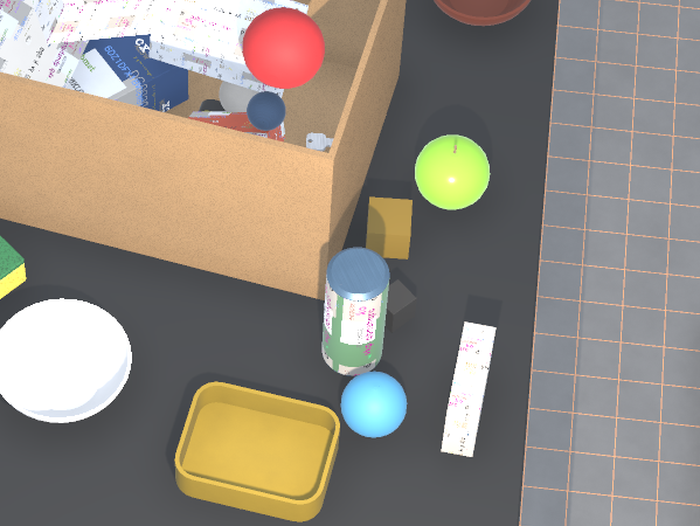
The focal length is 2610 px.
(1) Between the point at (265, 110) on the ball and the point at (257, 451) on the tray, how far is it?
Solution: 0.3 m
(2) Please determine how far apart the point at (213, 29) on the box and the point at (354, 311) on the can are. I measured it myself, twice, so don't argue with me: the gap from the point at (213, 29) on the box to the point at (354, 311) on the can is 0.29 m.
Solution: 0.29 m
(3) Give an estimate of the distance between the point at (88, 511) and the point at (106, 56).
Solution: 0.43 m
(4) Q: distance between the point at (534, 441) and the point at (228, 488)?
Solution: 0.91 m
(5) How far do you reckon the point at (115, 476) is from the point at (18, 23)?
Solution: 0.42 m
